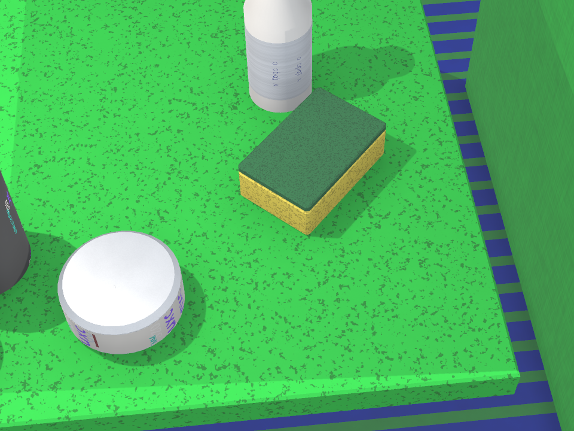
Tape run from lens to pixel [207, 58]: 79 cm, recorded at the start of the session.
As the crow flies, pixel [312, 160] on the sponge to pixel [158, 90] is 15.7 cm.
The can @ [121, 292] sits 62.4 cm from the camera.
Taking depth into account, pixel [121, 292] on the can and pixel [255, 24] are 20.9 cm apart.
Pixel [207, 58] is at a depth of 79 cm.
